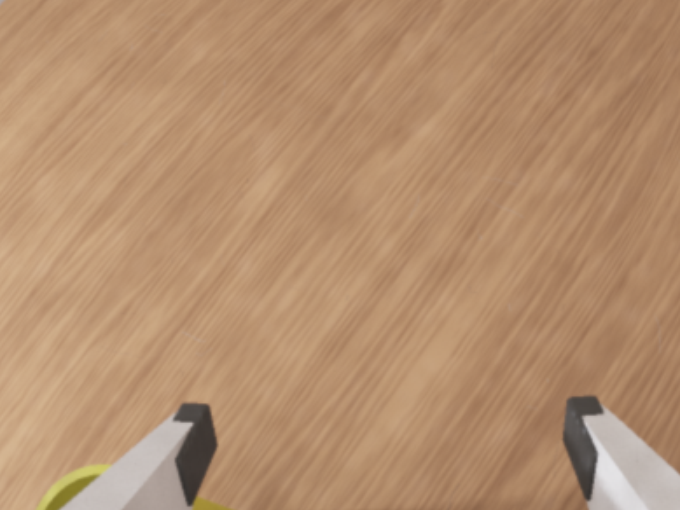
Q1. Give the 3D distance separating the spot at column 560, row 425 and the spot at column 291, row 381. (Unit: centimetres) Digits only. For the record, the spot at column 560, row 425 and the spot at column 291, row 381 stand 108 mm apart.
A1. 10.8

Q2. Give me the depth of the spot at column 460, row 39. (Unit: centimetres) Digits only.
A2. 30.9

